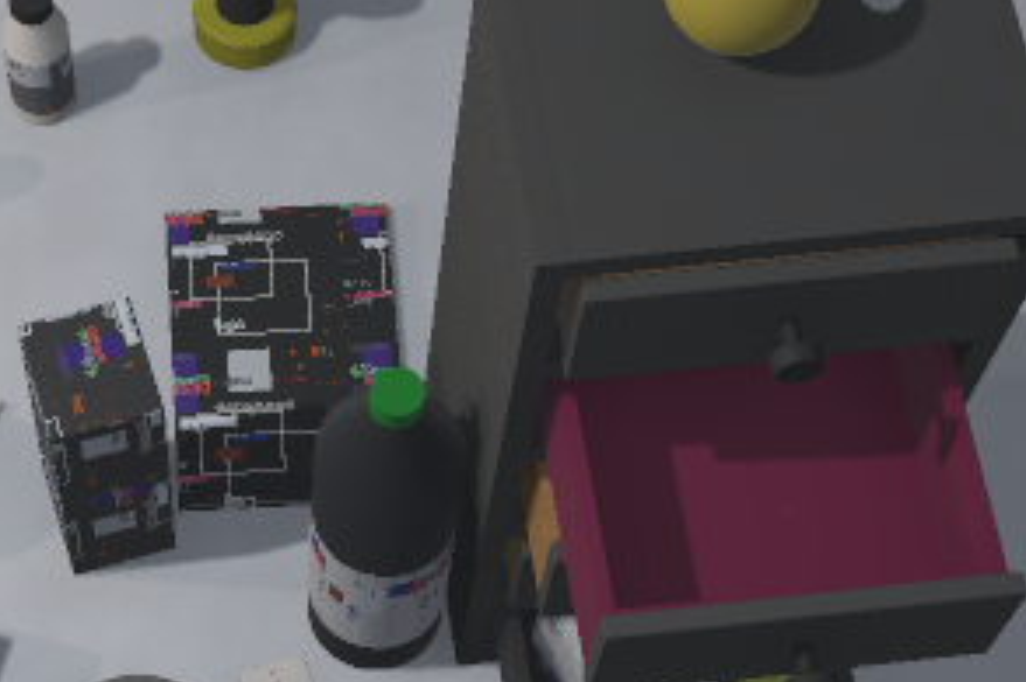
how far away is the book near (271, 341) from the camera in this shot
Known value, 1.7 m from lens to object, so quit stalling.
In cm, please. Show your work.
Depth = 170.0 cm (your figure)
So the depth is 170.0 cm.
